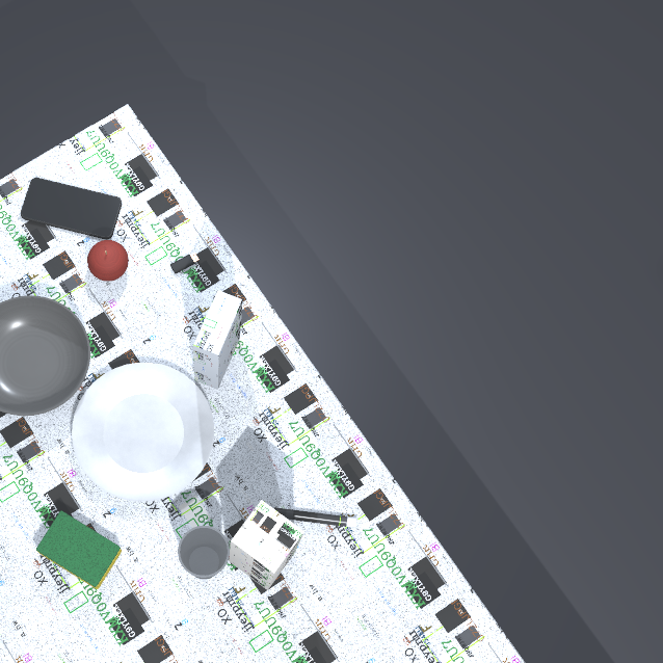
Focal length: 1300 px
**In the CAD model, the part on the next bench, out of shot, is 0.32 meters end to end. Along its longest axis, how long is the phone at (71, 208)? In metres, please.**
approximately 0.15 meters

